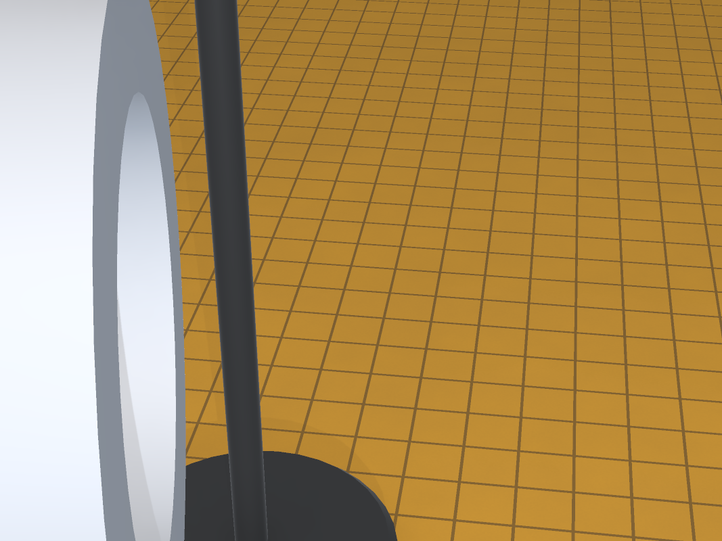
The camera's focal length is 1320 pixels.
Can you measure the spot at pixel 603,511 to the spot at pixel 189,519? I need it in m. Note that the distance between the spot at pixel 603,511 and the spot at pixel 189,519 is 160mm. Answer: 0.16
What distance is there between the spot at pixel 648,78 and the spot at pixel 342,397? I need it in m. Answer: 0.402
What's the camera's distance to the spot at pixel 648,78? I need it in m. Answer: 0.874
